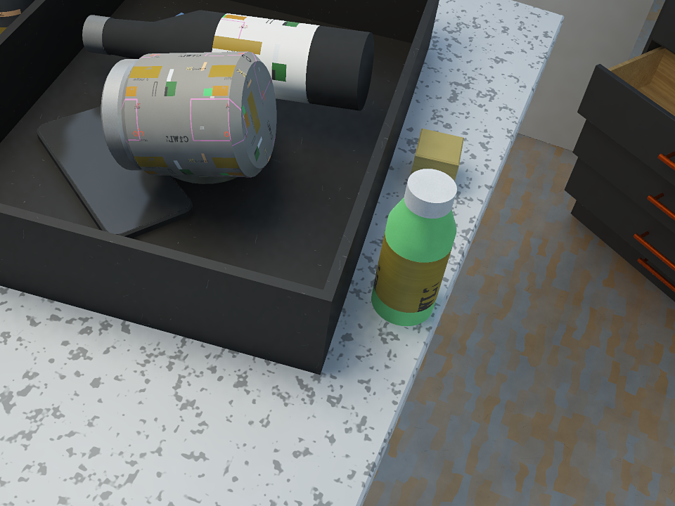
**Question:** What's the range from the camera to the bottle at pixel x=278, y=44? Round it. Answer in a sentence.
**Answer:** That's 61 centimeters.

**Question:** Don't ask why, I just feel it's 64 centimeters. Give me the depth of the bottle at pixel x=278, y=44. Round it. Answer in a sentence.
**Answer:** I'd say 61 centimeters.

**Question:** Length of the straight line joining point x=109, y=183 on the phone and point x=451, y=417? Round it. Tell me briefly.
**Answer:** Around 114 centimeters.

